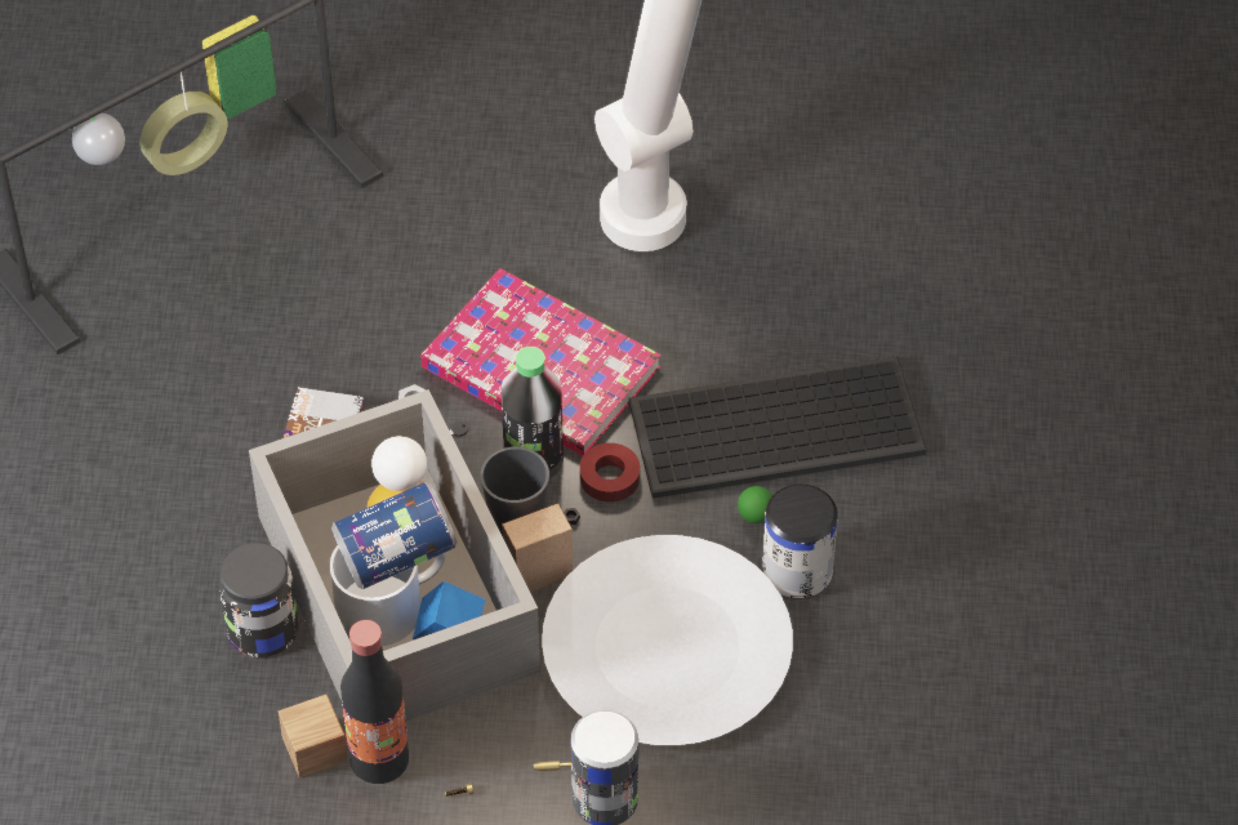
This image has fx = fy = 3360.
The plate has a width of 0.25 metres.
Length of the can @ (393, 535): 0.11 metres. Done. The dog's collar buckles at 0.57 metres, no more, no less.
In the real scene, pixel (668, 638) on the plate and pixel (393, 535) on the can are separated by 0.32 metres, point to point.
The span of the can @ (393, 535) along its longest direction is 0.11 metres.
